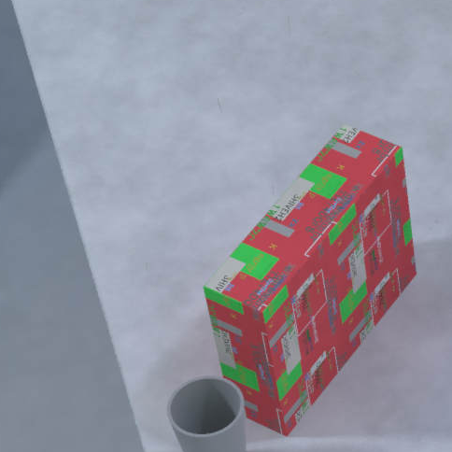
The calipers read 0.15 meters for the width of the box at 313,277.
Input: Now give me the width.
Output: 0.15 meters
